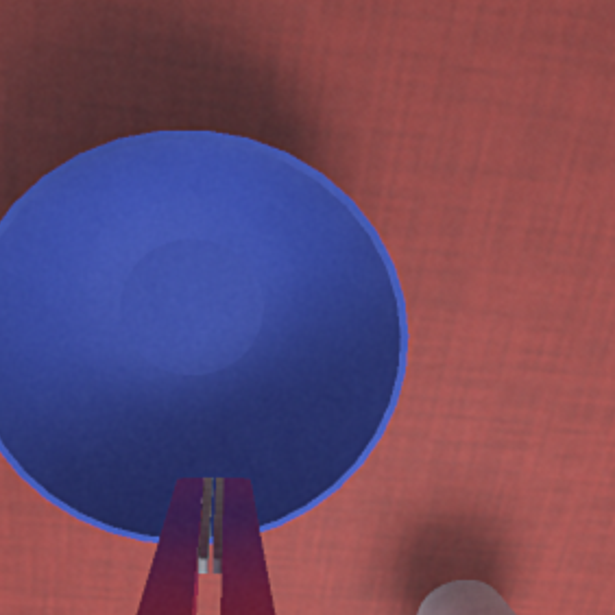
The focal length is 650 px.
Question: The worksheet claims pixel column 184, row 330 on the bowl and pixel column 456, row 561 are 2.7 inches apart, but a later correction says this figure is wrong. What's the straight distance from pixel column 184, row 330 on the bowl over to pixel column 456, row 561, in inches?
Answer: roughly 8.1 inches

